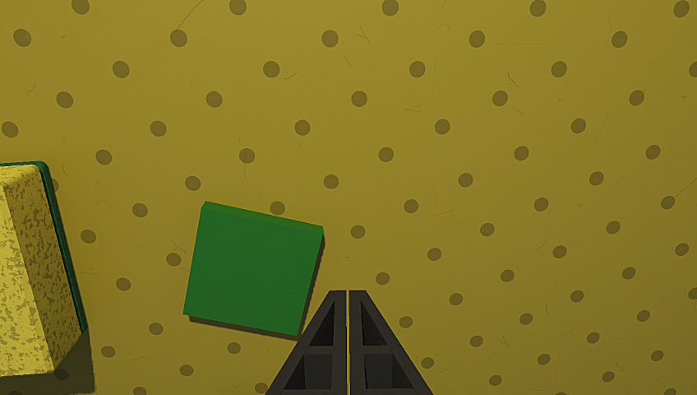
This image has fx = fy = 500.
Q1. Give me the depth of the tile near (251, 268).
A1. I'd say 246 mm.

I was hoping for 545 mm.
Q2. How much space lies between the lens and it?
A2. It's roughly 246 mm from the lens.

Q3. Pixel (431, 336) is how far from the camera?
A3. I'd estimate 275 mm.

